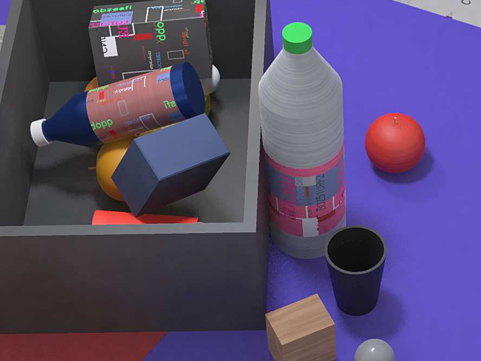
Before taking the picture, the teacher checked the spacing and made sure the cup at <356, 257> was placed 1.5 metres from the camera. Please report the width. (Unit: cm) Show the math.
Distance = 150.0 cm (as stated)
Opposite edges: (330, 276), (384, 263)
Span in the image = sqrt((384 - 330)^2 + (276 - 263)^2) = 56 px
Focal length: about 1440 px
Real span = distance * span in the image / focal length = 150.0 * 56 / 1440 = 5.8 cm
